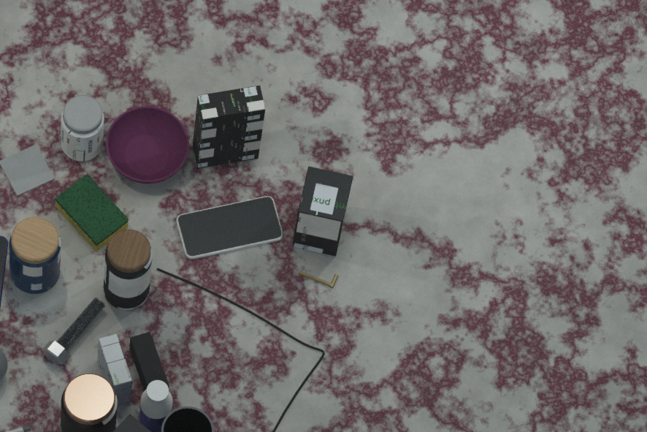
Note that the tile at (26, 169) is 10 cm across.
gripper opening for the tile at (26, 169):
10 cm
